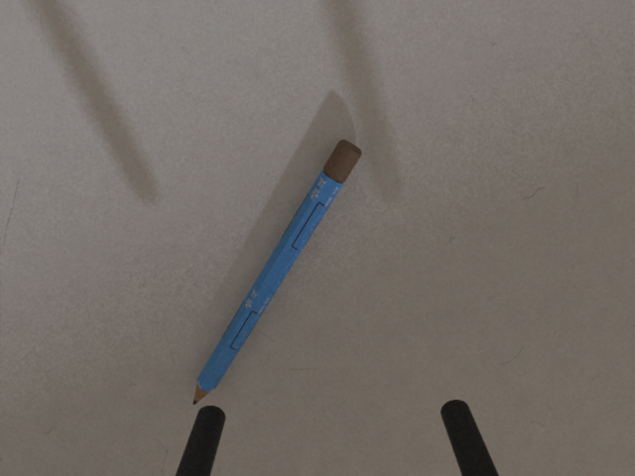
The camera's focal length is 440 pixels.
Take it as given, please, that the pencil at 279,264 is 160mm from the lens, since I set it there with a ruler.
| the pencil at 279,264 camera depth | 160mm |
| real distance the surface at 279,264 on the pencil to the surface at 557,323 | 116mm |
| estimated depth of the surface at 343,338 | 181mm |
